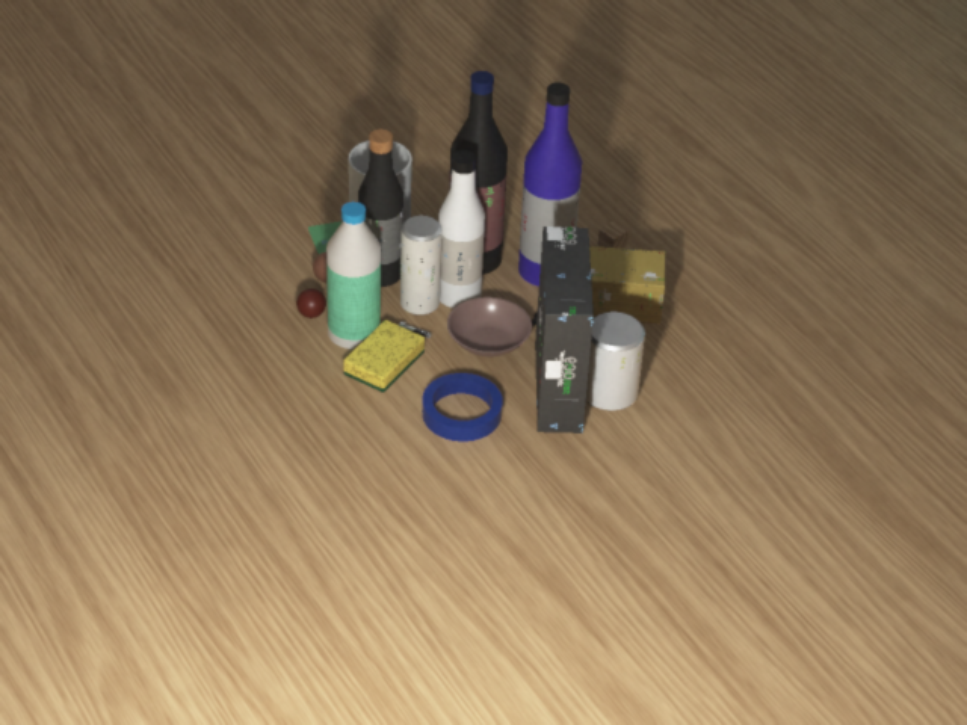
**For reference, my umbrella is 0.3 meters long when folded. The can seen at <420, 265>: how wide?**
around 0.05 meters

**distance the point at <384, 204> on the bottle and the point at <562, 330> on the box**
around 0.36 meters

